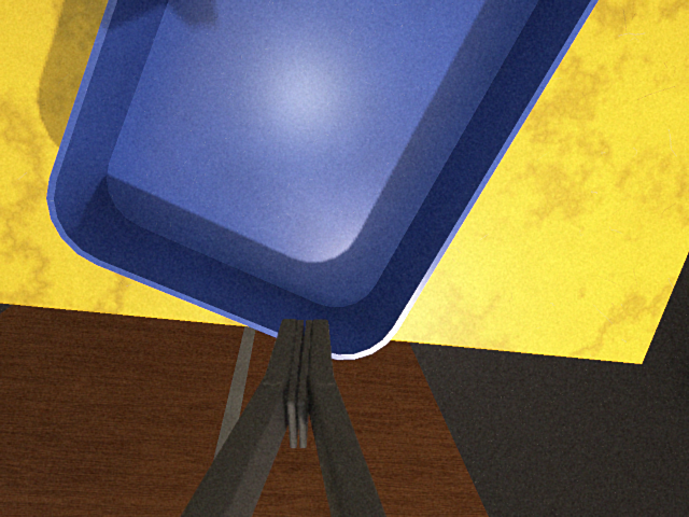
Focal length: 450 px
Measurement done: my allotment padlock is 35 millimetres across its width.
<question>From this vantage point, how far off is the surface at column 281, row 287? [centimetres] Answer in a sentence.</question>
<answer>I'd estimate 32.8 cm.</answer>
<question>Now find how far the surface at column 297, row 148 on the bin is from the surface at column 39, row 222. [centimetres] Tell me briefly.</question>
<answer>Approximately 17.8 cm.</answer>
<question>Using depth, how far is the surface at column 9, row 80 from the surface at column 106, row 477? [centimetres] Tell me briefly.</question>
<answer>Roughly 51.5 cm.</answer>
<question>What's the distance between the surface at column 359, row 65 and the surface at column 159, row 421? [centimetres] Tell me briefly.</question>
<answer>63 cm</answer>
